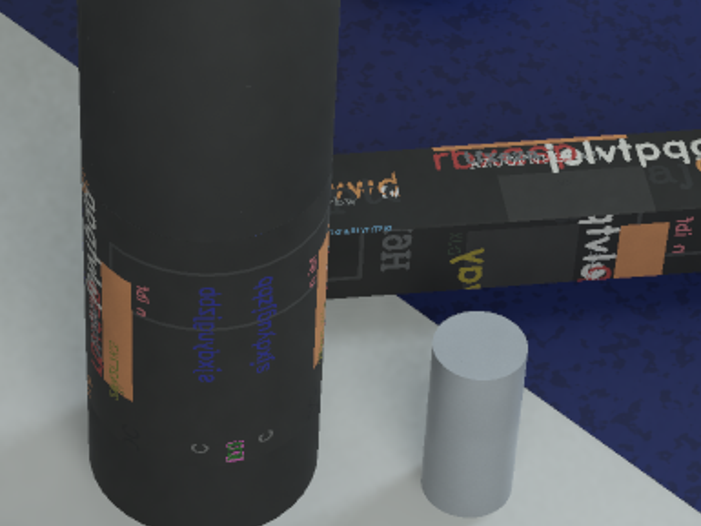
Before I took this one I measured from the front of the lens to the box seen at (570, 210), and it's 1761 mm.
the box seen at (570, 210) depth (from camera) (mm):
1761
